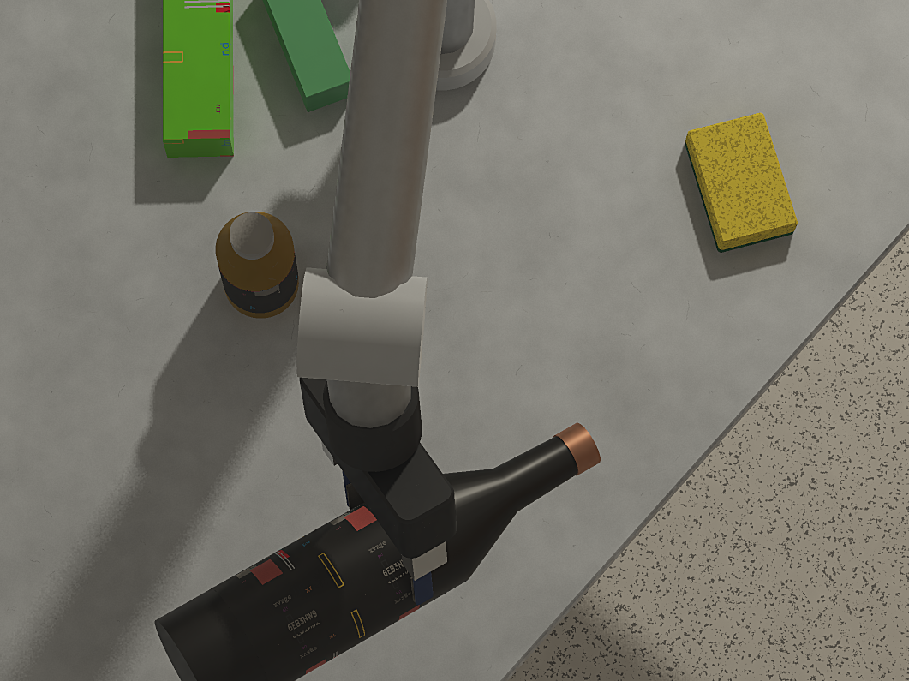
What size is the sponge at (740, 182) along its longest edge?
0.09 m
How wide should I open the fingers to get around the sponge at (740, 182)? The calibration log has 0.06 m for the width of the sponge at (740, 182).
0.06 m
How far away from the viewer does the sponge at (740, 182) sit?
1.94 m
